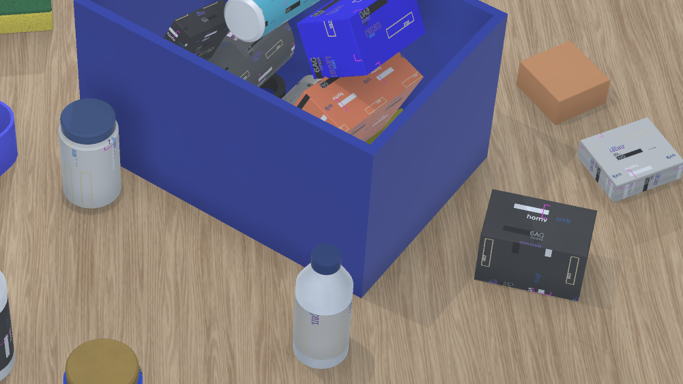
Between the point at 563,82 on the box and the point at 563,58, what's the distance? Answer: 0.04 meters.
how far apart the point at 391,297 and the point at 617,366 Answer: 0.25 meters.
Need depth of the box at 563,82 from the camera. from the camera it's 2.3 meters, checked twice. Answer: 2.3 meters.
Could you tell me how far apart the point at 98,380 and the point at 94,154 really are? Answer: 0.33 meters.
